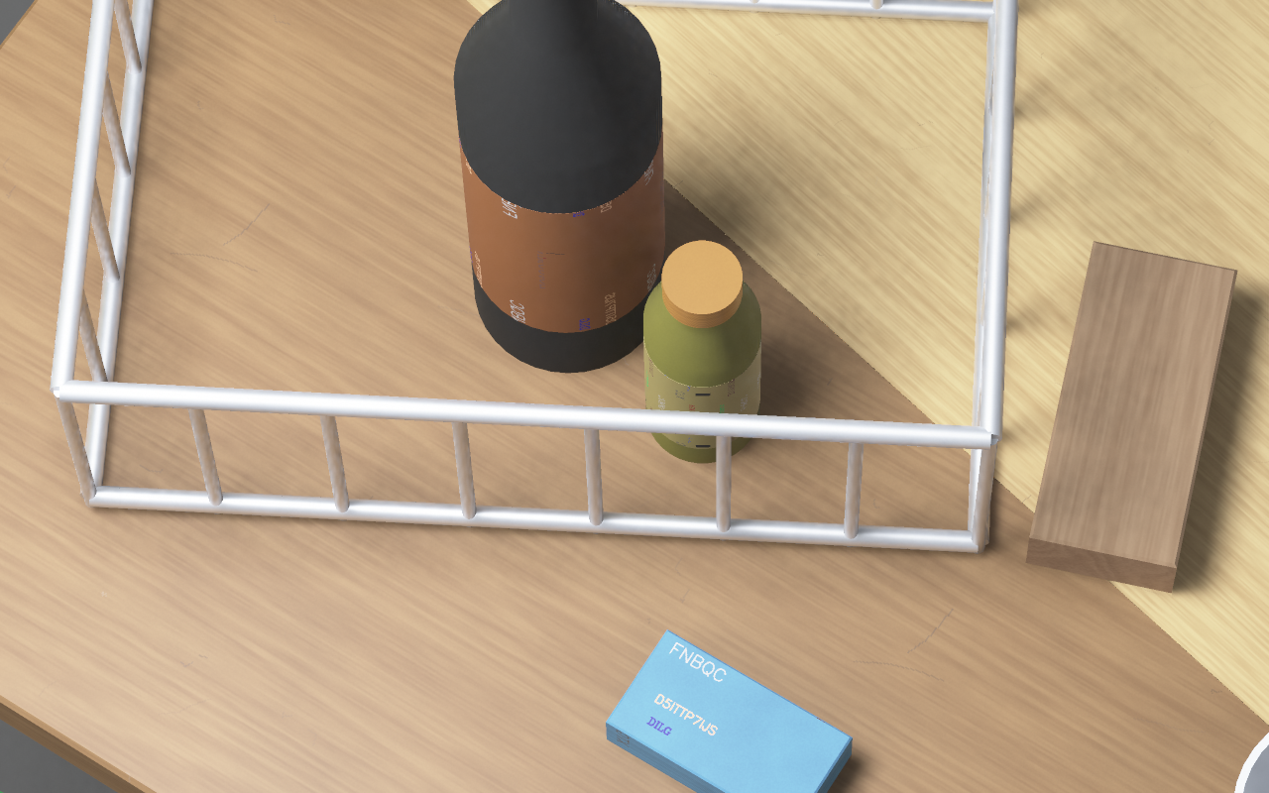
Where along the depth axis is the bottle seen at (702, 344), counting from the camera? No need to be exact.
7 feet from the camera.

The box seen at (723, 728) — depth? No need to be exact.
Maybe 7 feet.

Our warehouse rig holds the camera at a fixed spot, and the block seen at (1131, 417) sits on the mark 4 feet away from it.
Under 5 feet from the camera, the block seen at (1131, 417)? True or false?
true

